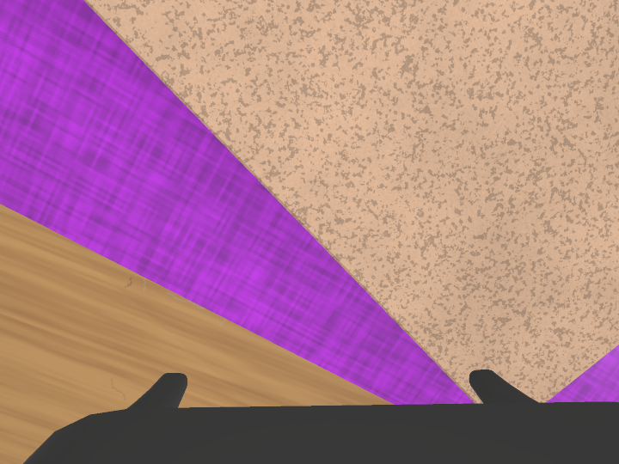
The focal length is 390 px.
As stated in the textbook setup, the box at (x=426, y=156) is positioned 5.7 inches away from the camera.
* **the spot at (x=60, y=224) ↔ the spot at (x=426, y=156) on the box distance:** 7 inches
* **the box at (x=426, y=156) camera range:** 5.7 inches
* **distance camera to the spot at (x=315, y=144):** 5.6 inches
